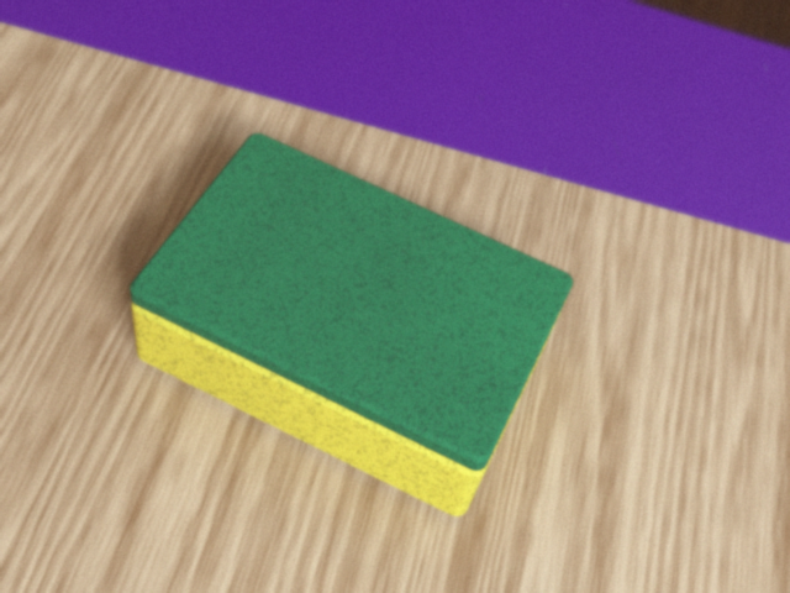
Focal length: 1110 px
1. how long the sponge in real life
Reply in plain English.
Along its longest axis, the sponge measures 3.6 inches.
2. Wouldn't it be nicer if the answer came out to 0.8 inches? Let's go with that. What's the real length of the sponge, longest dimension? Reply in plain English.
Along its longest axis, the sponge measures 3.6 inches.
